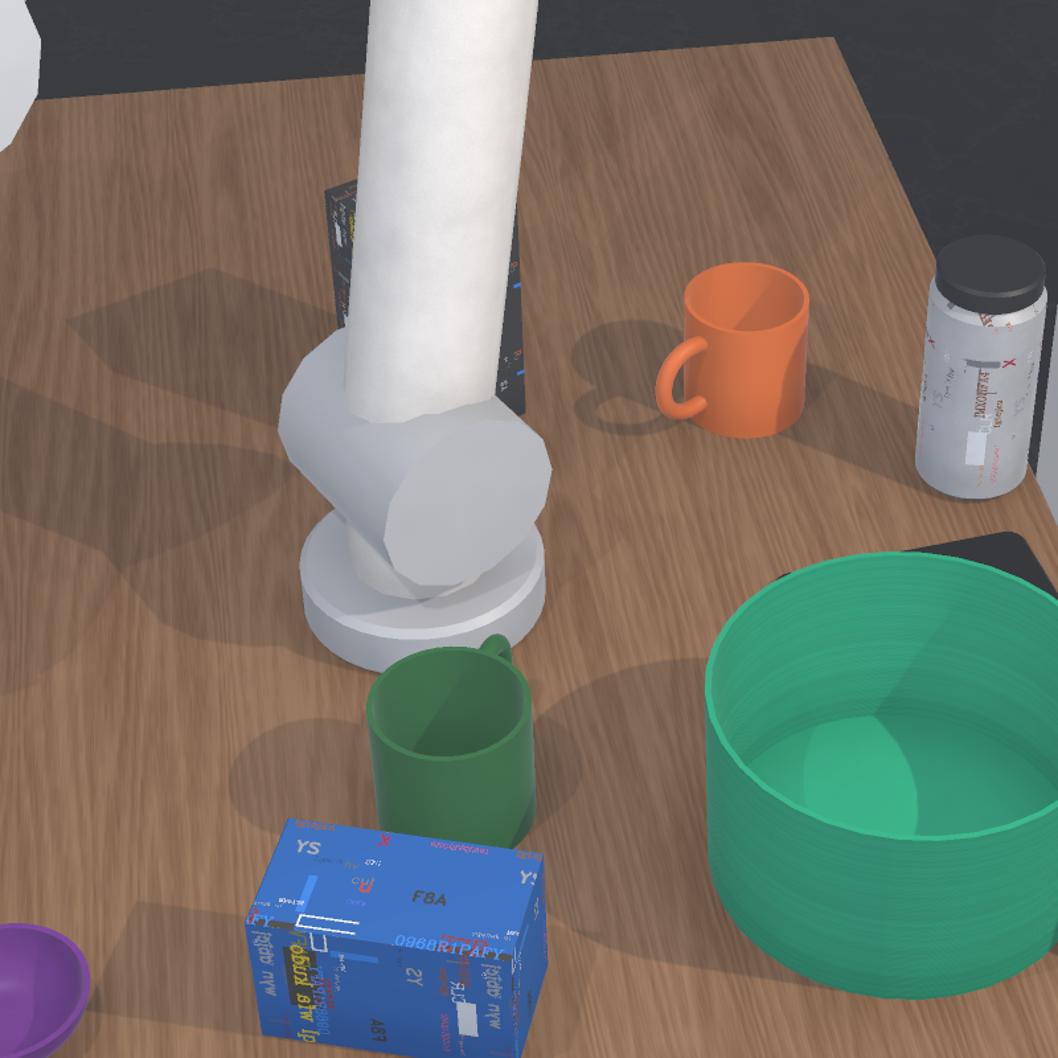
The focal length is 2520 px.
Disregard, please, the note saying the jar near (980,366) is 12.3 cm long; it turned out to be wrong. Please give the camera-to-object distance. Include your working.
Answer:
Real size ~ 15.8 cm
Opposite edges: (969, 499), (993, 236)
Size in pixels = sqrt((993 - 969)**2 + (499 - 236)**2) = 264 px
Distance from the camera = focal length * real size / size in pixels = 2520 * 15.8 / 264 = 150.8 cm
